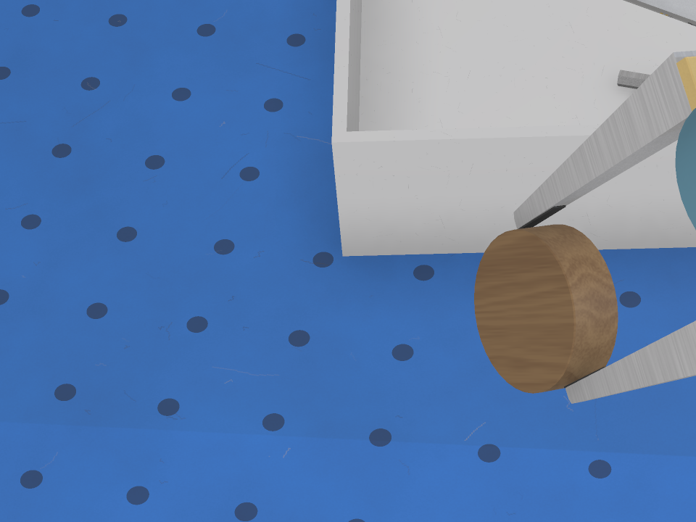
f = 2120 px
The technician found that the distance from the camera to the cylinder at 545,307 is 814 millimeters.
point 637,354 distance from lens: 780 millimeters
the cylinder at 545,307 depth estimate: 814 millimeters
